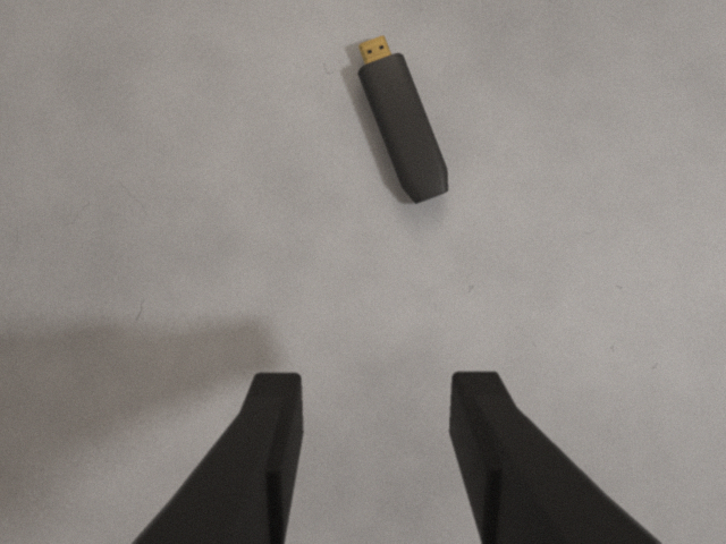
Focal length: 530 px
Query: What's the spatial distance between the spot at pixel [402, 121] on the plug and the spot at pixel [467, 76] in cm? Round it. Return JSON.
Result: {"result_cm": 3}
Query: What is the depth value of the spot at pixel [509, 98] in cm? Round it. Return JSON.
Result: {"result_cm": 16}
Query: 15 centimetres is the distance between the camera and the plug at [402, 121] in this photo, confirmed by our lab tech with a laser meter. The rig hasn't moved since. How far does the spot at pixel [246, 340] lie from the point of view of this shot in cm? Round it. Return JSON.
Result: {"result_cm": 15}
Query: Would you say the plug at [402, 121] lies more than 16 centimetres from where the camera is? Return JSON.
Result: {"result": false}
